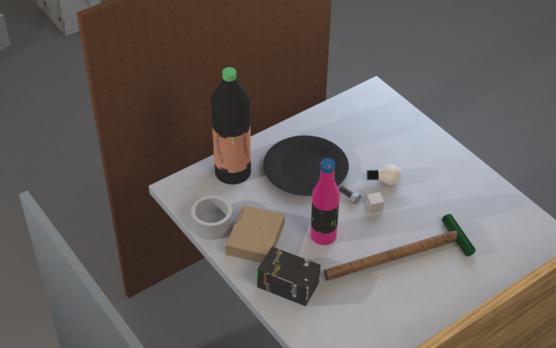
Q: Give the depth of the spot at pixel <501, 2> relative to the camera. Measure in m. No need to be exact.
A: 4
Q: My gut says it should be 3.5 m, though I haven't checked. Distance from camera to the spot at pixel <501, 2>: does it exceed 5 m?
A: no
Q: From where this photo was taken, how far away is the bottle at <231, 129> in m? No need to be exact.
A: 2.1
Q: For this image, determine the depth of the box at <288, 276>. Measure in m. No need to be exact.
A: 2
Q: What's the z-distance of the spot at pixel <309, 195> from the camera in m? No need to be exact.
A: 2.2
